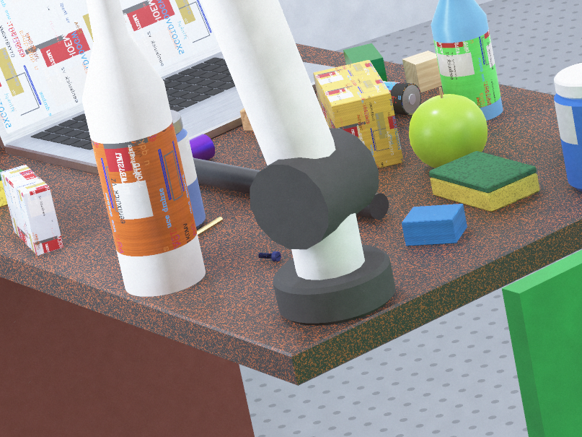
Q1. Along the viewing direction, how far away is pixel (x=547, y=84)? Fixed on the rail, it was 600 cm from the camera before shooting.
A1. 600 cm.

